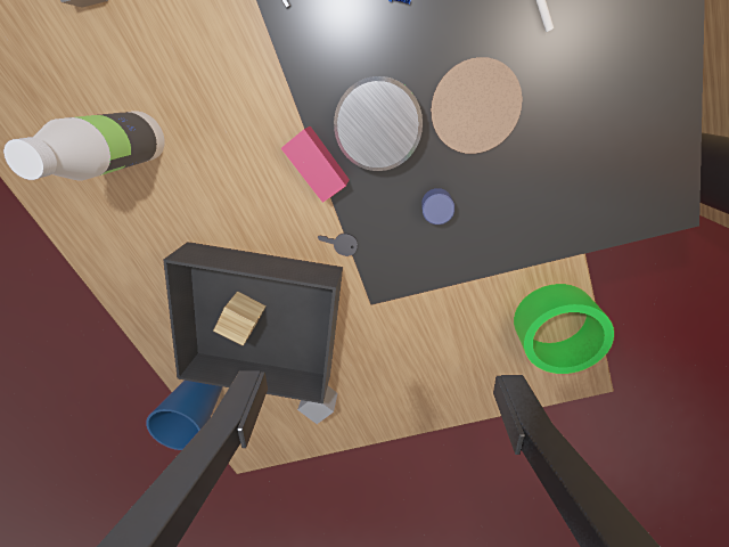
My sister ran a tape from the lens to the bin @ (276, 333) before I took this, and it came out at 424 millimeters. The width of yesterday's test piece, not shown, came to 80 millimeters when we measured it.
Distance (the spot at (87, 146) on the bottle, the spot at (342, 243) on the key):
206 millimeters
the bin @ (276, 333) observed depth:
424 millimeters
